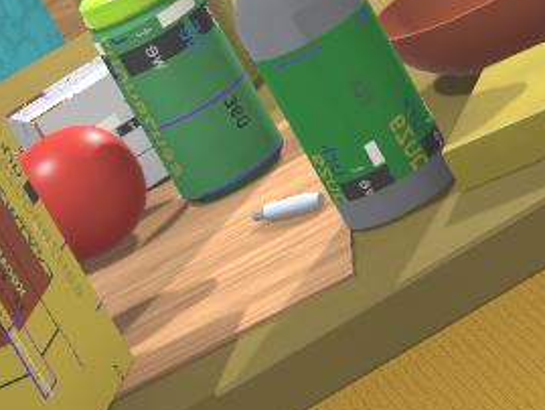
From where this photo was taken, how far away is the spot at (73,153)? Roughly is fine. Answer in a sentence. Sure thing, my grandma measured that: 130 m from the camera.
I think there's been a mix-up: it looks like 134 centimetres, not 130 m.
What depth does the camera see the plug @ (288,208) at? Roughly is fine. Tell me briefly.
Around 124 centimetres.
